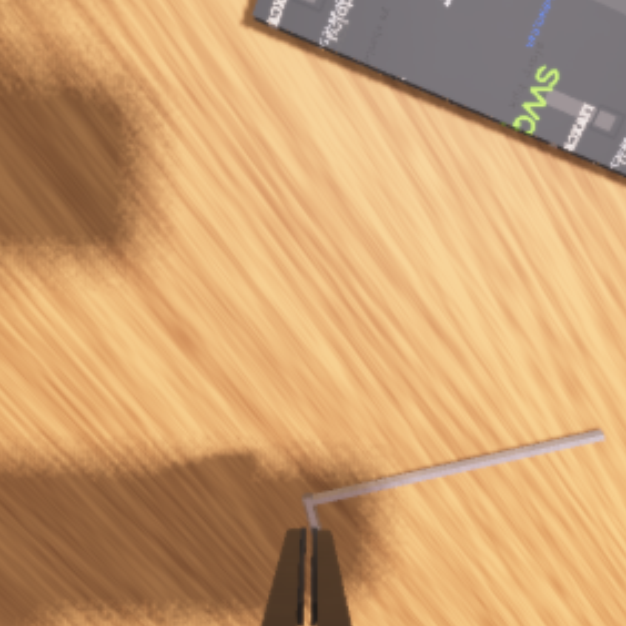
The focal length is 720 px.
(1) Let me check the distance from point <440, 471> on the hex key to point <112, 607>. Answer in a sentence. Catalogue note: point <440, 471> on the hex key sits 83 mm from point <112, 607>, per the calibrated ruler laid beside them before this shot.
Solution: That's given as 83 mm.
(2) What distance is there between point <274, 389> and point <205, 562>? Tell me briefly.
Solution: Straight line: 46 mm.
